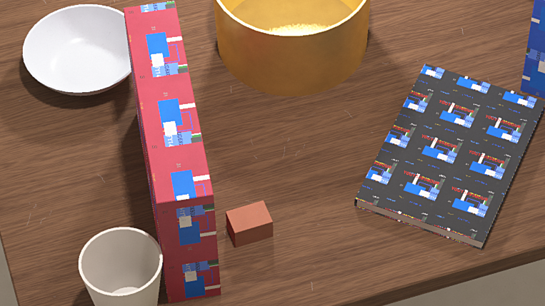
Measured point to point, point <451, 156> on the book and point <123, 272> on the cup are 0.42 m apart.
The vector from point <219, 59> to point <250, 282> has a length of 0.35 m.
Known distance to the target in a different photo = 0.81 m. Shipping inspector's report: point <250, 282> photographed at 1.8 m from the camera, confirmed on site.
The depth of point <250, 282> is 1.8 m.
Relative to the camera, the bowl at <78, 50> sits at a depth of 2.03 m.
